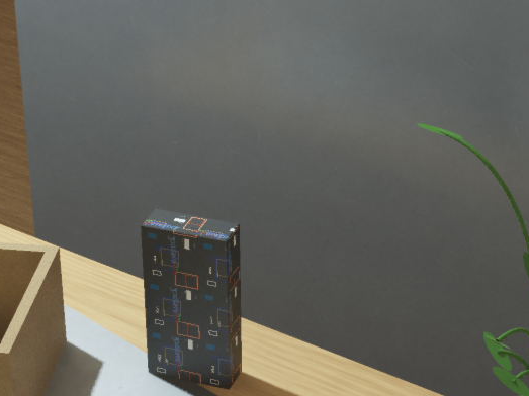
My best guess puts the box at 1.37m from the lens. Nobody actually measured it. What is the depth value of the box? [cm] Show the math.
Physical size: about 9.9 cm
Edges: (145, 300), (240, 298)
Apparent size = sqrt((240 - 145)^2 + (300 - 298)^2) = 95 px
Focal length: about 1740 px
Distance = focal length * physical size / apparent size = 1740 * 9.9 / 95 = 181.3 cm
